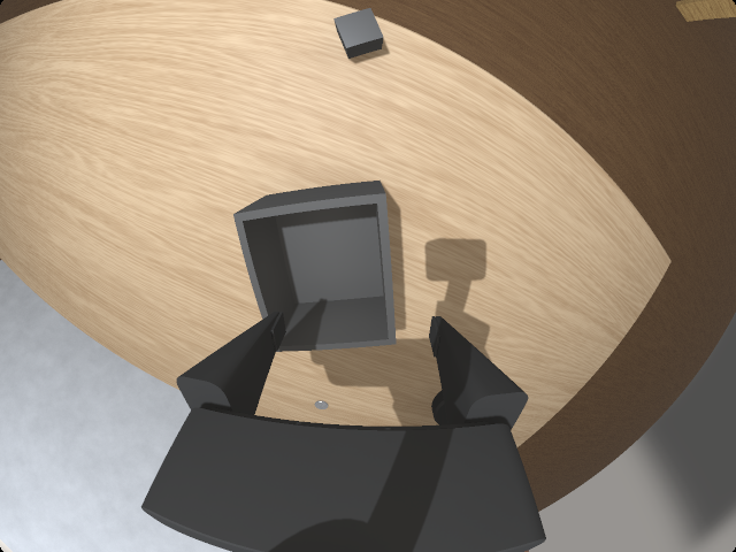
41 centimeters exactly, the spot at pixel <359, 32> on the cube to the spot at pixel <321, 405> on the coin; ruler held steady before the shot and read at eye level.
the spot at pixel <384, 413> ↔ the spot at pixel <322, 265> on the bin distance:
23.7 centimeters.
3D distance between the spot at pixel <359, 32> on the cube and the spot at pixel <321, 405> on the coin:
41 centimeters.
